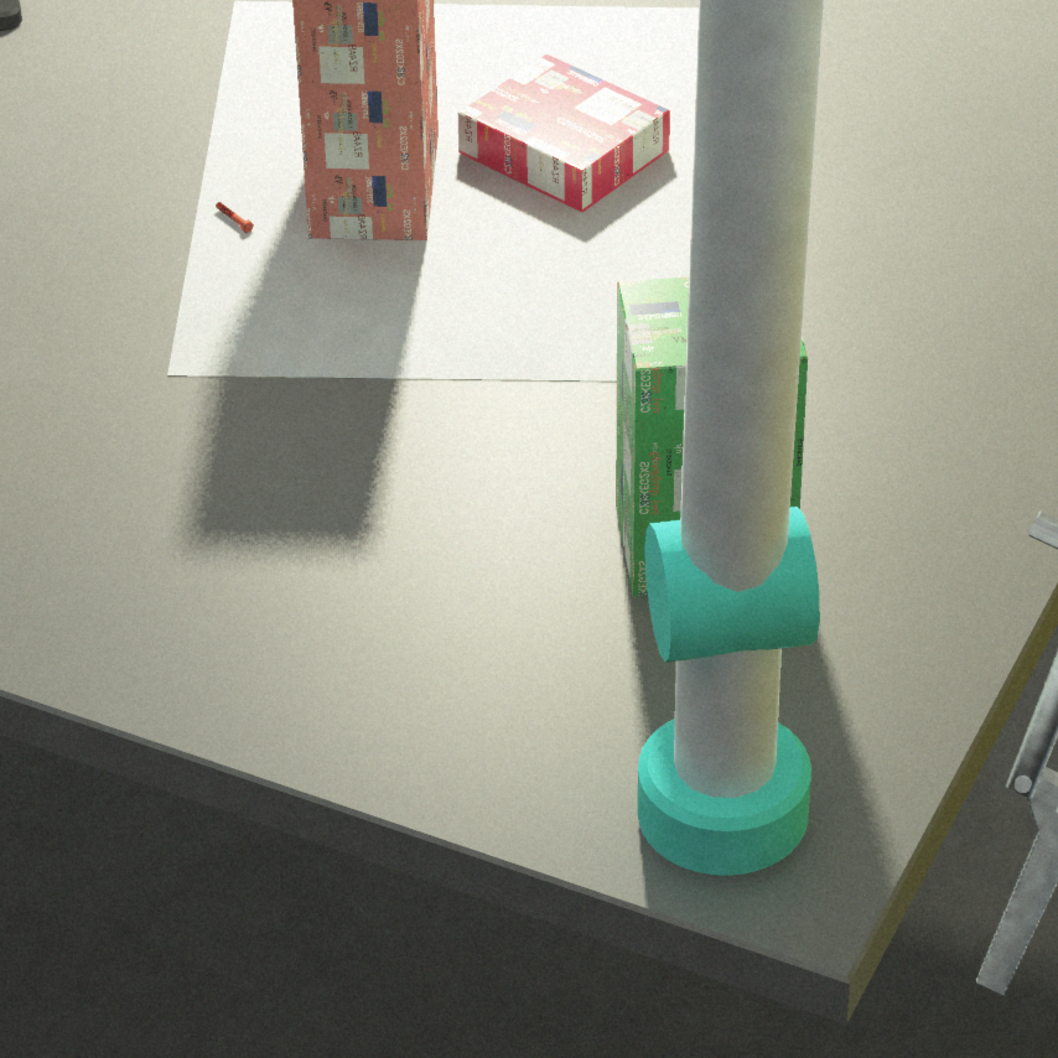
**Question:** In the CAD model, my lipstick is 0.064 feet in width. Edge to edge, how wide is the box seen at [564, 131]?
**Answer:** About 0.3 feet.

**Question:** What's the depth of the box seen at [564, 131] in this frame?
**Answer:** About 5.9 feet.

